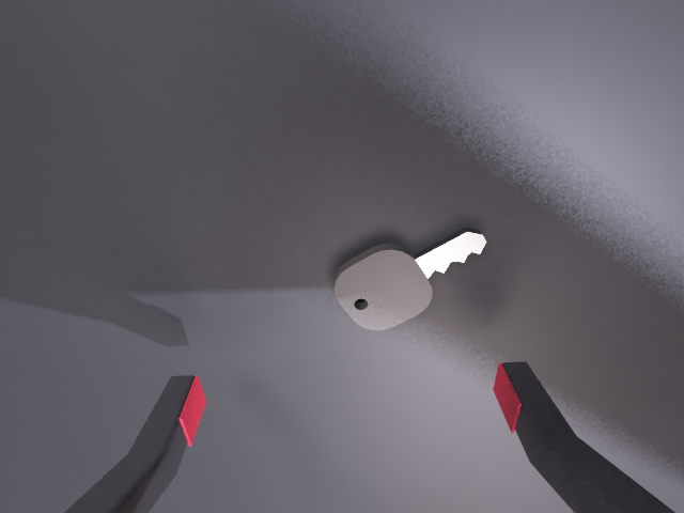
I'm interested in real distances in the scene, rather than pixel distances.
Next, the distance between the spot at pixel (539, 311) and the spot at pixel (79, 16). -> My estimate is 13.8 cm.
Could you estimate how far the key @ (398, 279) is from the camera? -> Depth: 11.3 cm.
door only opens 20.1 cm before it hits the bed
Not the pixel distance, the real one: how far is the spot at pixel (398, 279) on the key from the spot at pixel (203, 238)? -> I get 5.4 cm.
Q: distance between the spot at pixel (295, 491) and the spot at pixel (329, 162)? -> It comes to 14.3 cm.
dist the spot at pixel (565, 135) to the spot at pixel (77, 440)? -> Looks like 19.1 cm.
